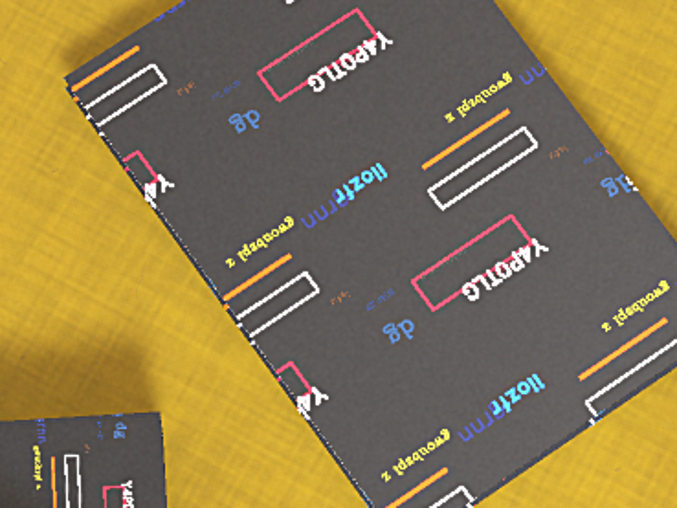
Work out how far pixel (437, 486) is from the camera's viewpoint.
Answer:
About 1.46 m
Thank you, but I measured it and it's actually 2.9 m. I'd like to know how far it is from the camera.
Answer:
2.9 m
